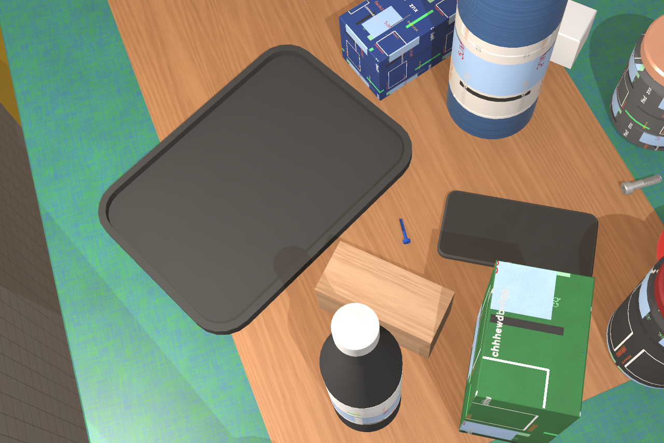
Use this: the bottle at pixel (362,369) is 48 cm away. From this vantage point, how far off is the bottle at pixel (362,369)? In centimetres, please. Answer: Based on your figure, 48 cm.
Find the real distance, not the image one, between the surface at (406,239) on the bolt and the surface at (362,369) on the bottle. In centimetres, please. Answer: I get 21 cm.
